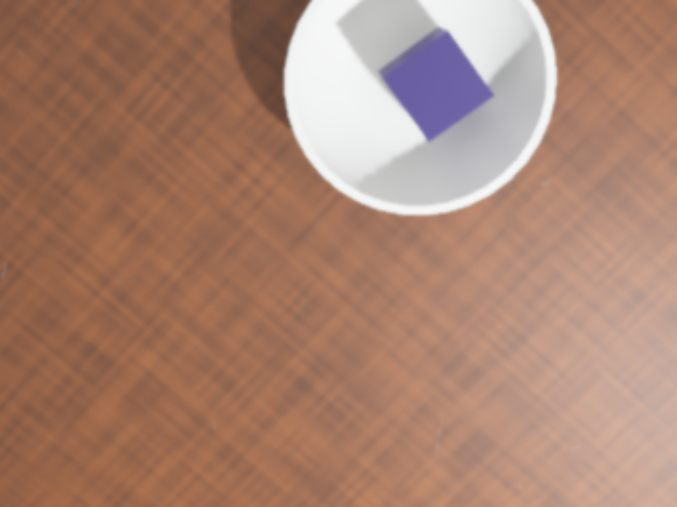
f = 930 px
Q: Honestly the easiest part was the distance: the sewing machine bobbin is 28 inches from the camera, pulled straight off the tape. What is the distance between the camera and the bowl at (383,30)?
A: 14.3 inches
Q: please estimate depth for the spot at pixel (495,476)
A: 16.8 inches
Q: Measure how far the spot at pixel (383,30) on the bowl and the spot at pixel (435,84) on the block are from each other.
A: 1.6 inches
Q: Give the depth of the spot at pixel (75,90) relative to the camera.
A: 14.7 inches
